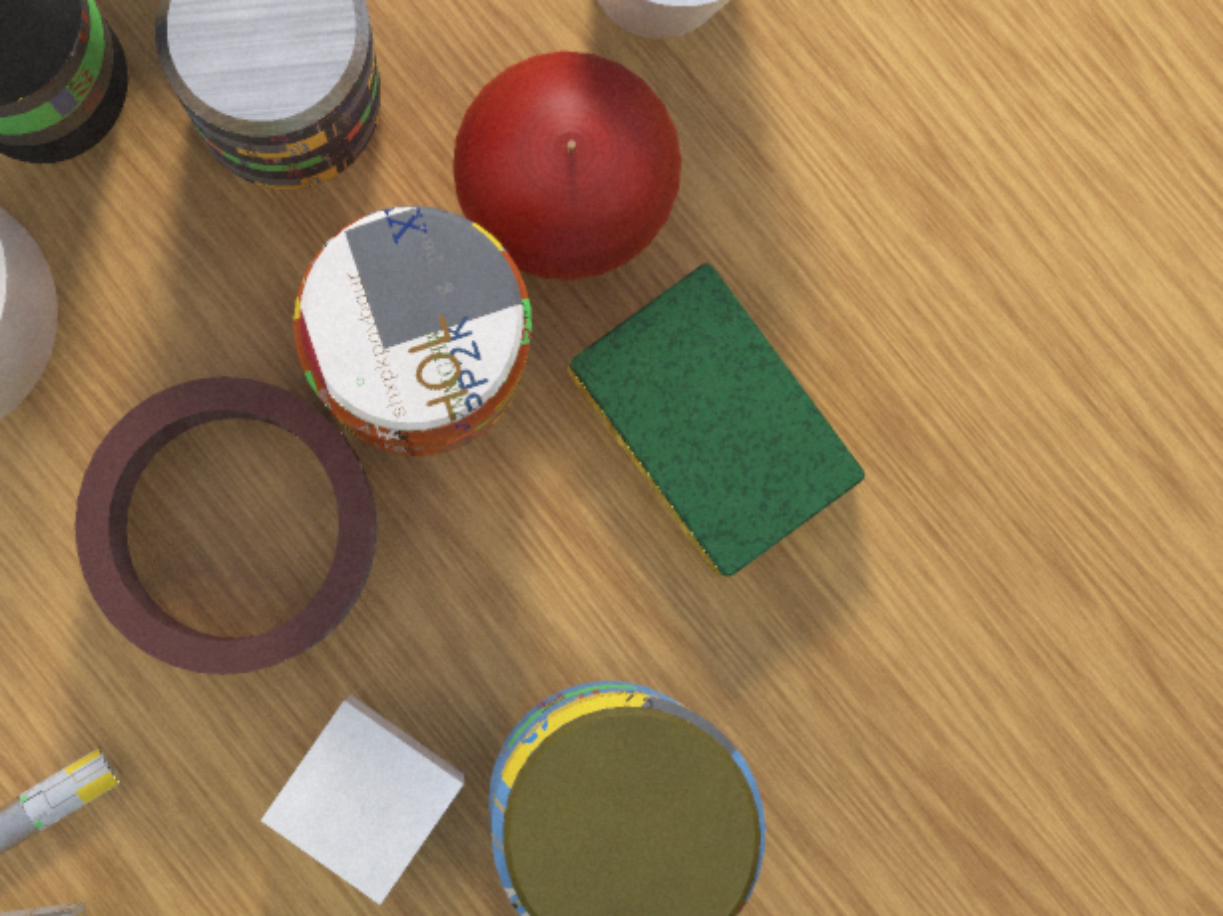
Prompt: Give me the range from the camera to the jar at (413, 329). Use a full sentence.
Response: The camera depth at the jar at (413, 329) is 0.823m.

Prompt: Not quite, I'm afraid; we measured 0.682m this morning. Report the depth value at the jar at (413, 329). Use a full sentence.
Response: The jar at (413, 329) is at a depth of 0.682m.

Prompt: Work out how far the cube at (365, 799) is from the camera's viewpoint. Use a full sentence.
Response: The z-distance from the camera to the cube at (365, 799) is 0.733m.

